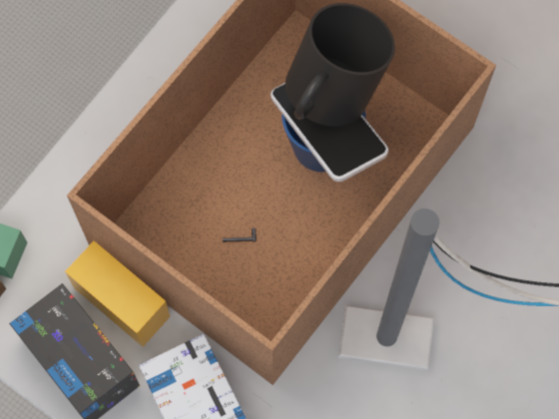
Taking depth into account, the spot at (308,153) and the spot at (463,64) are 0.6 ft apart.
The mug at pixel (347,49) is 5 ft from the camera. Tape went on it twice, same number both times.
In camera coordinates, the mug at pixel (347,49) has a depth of 5 ft.
